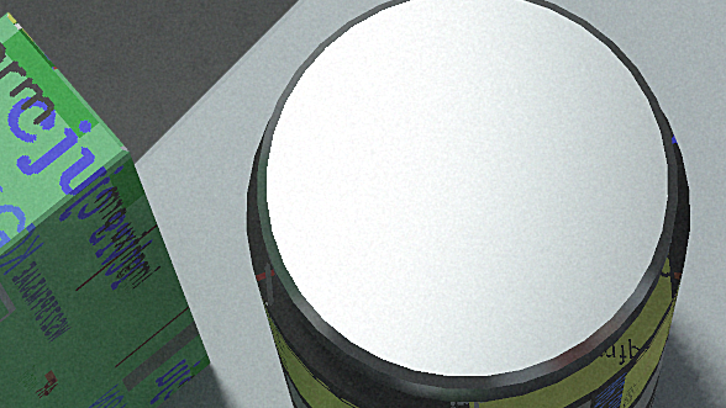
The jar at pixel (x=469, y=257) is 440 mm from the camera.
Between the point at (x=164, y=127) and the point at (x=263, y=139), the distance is 695 mm.
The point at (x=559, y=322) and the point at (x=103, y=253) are 69 mm apart.
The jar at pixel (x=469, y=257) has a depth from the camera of 440 mm.
